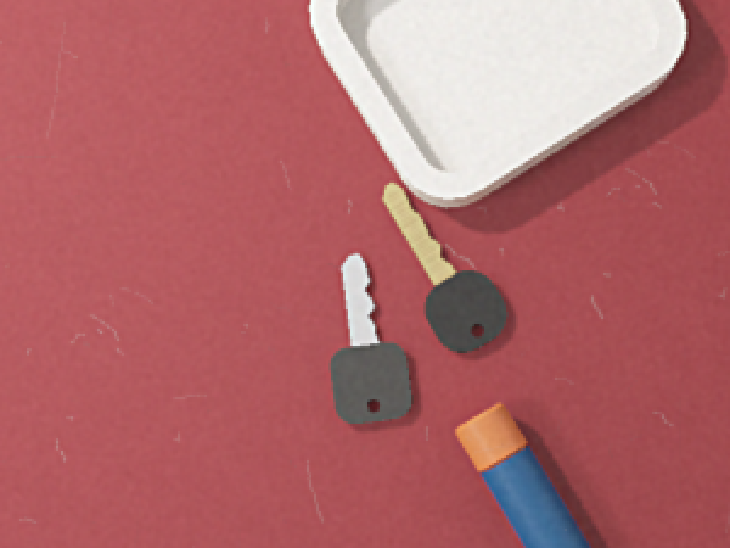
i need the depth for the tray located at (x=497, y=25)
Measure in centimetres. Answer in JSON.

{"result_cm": 31.9}

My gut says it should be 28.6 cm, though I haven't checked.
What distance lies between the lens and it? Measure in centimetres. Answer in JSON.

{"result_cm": 31.9}

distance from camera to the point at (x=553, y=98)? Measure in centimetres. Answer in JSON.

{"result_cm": 31.4}

